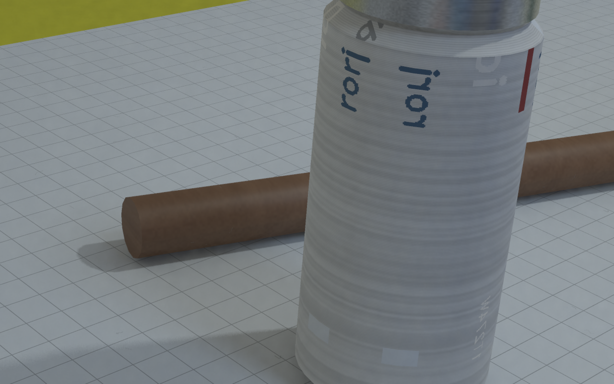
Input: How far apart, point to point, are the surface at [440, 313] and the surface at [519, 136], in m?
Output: Close to 0.06 metres.
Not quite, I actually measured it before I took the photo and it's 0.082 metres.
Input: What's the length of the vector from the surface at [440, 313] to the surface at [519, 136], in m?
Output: Straight line: 0.082 metres.
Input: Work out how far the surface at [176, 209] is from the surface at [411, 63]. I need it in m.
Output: I get 0.221 metres.
